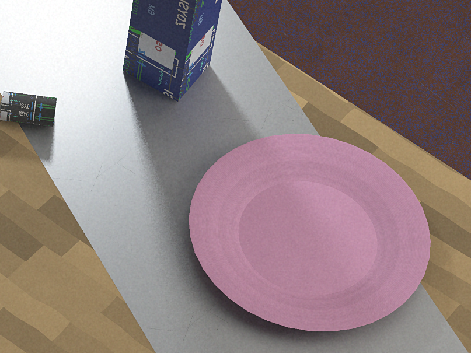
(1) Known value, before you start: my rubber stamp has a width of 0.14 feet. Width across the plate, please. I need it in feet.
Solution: 0.9 feet
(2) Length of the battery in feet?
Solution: 0.2 feet
